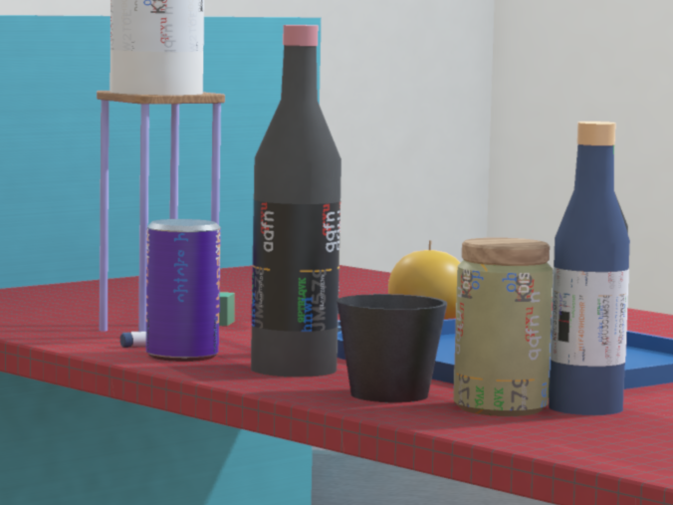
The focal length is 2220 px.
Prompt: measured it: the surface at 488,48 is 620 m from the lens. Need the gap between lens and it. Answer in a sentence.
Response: 620 m can't be right. It looks like about 6.66 m.

